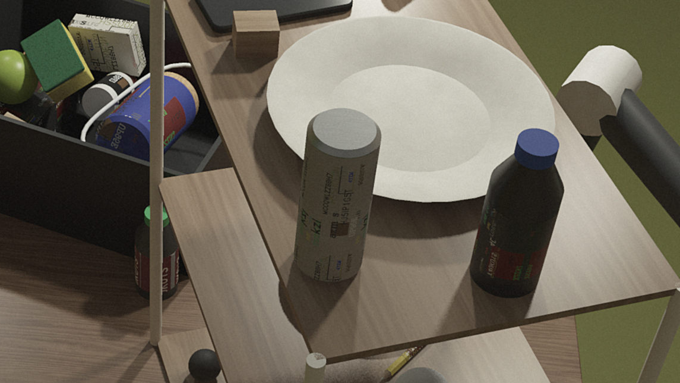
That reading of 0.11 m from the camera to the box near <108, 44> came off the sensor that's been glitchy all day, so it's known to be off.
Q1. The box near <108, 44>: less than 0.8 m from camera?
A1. no

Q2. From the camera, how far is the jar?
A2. 1.71 m

